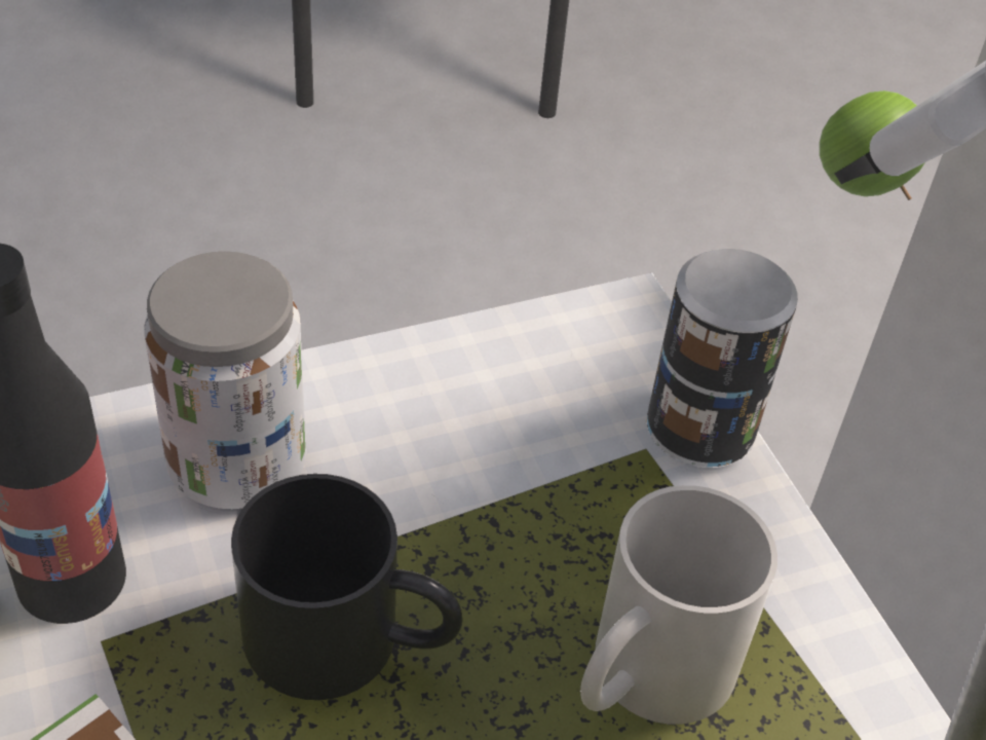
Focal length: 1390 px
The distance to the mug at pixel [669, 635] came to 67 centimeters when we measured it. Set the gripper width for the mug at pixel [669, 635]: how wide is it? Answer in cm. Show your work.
Depth = 67.0 cm (given)
Edges: (608, 588), (756, 625)
Span in the image = √((756 - 608)² + (625 - 588)²) = 153 px
Physical span = depth × span in the image / focal length = 67.0 × 153 / 1390 = 7.4 cm
